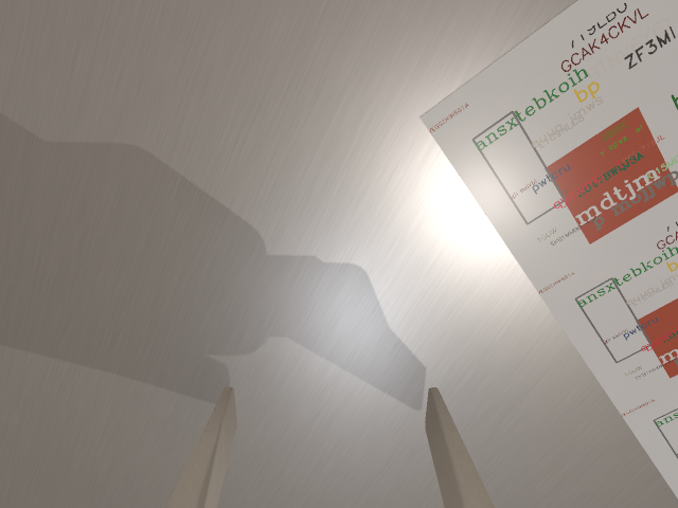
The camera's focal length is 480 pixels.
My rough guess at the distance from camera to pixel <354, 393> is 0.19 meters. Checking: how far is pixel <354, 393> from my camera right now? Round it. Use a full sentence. The camera sees pixel <354, 393> at a depth of 0.16 meters.
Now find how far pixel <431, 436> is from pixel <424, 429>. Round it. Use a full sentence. Going straight from pixel <424, 429> to pixel <431, 436> covers 0.02 meters.
